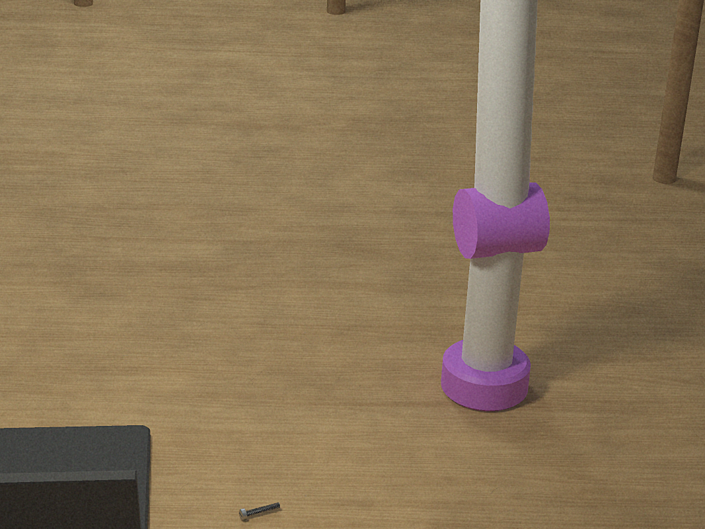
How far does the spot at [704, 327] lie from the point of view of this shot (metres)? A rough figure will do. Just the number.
1.58

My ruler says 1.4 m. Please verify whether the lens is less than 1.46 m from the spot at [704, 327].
Yep

